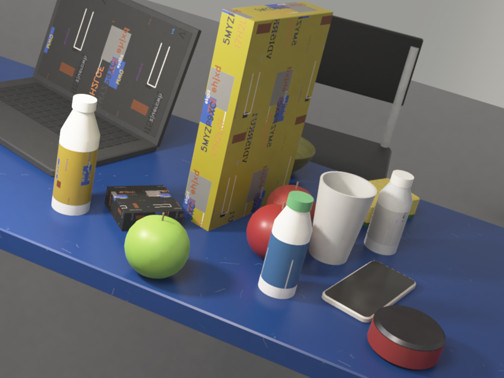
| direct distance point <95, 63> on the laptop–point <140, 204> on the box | 40.1cm |
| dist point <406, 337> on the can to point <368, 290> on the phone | 13.6cm |
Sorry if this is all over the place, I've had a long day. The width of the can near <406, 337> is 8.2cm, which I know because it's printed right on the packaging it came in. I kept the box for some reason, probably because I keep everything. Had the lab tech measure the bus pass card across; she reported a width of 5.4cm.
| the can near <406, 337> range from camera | 91.4cm |
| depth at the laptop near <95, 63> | 139.3cm |
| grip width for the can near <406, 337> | 8.2cm |
